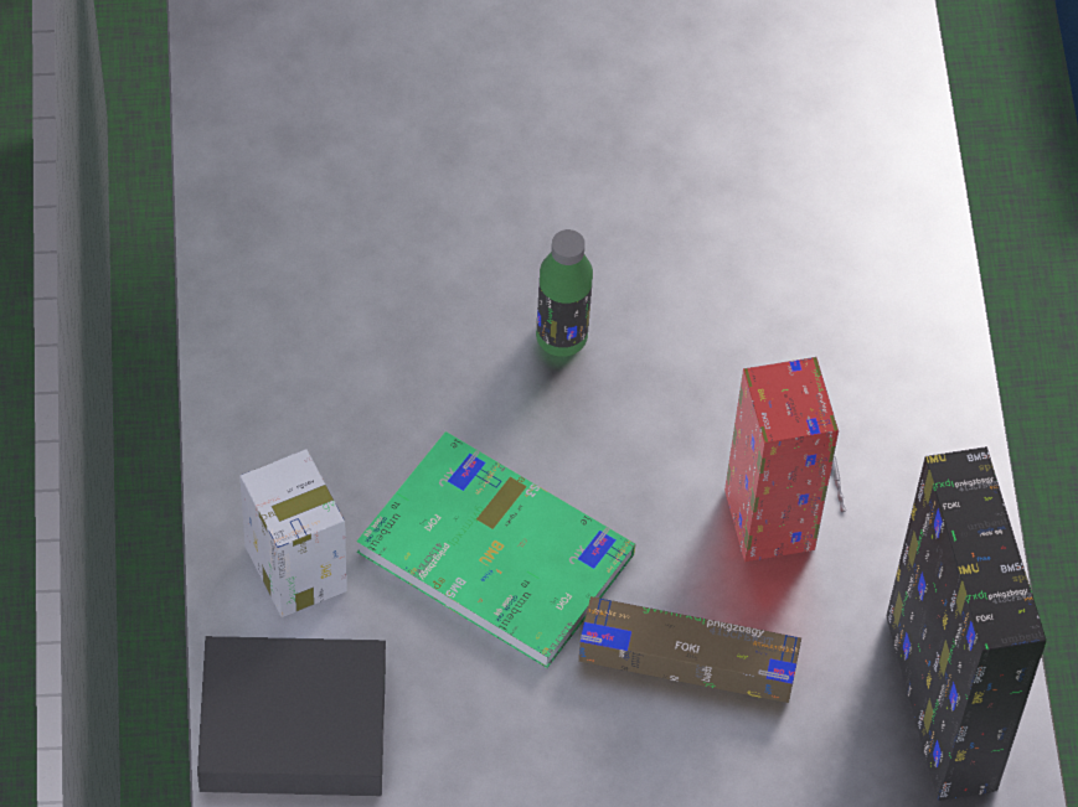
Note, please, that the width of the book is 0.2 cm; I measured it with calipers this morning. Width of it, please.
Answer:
I think there's been a mix-up: it looks like 0.2 m, not 0.2 cm.
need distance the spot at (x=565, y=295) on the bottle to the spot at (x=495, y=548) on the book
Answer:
0.24 m
